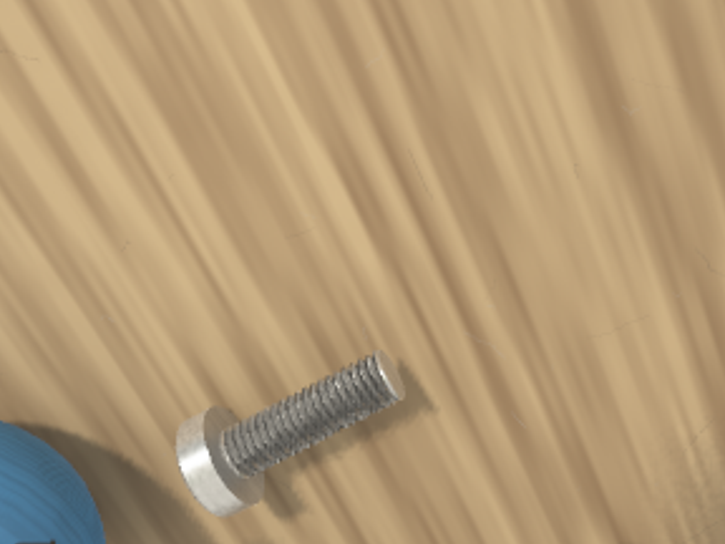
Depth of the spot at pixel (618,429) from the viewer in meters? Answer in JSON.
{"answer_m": 0.198}
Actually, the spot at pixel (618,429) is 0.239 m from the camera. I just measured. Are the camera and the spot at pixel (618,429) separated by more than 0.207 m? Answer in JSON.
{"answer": true}
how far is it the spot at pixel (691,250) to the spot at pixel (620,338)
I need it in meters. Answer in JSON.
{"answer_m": 0.029}
